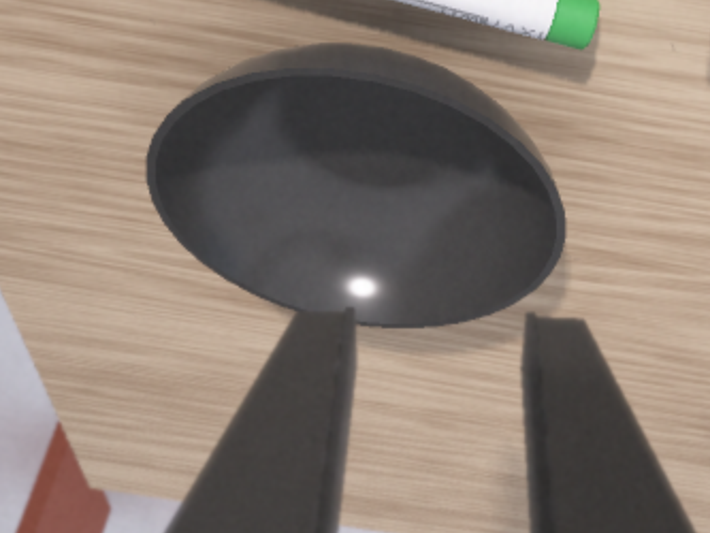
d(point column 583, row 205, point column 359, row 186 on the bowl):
3.2 inches.
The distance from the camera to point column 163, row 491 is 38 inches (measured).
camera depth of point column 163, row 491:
38 inches.
